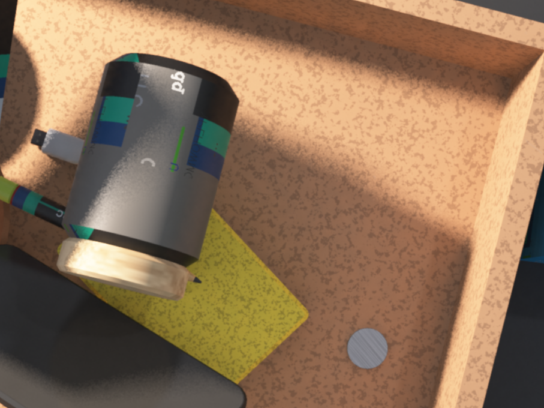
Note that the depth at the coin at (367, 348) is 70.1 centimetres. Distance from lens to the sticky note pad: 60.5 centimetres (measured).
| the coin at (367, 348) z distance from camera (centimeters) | 70.1 |
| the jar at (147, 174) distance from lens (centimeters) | 58.8 |
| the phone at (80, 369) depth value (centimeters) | 62.6 |
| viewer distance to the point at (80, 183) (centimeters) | 60.2 |
